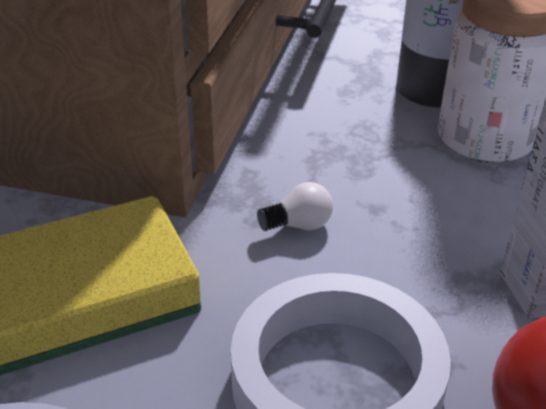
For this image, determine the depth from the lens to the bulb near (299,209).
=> roughly 450 millimeters
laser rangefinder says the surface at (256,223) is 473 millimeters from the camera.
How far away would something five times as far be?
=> 2365 millimeters
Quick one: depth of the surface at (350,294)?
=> roughly 396 millimeters
